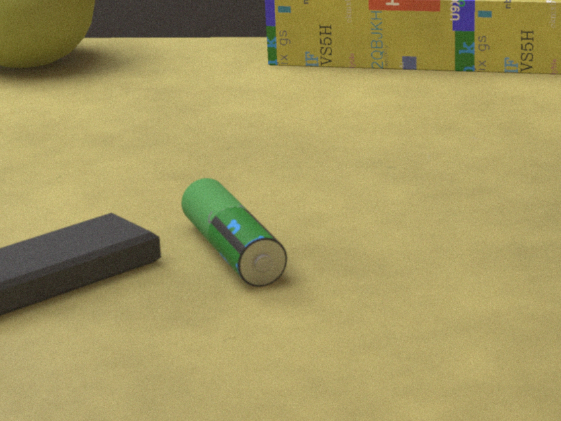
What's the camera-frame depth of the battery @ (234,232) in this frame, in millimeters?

The battery @ (234,232) is at a depth of 531 mm.

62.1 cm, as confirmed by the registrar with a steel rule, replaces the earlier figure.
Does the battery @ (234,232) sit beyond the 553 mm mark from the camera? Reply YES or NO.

YES

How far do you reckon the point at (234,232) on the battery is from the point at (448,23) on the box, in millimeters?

The distance from the point at (234,232) on the battery to the point at (448,23) on the box is 299 mm.

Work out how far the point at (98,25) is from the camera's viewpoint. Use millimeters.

The camera is separated from the point at (98,25) by 1206 mm.

